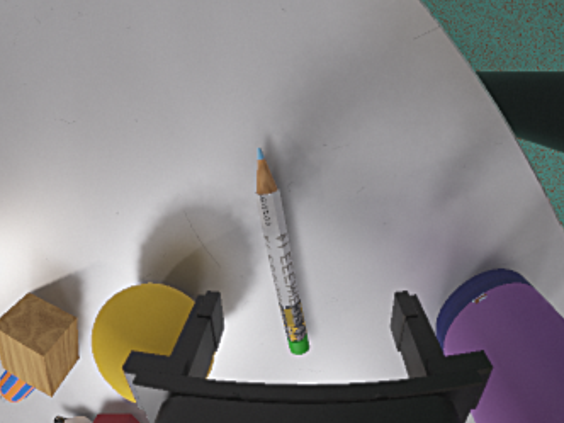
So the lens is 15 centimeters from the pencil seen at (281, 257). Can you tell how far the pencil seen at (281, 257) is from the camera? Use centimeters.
15 cm
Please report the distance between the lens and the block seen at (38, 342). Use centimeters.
15.7 cm
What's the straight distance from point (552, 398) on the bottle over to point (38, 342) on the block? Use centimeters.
22.8 cm
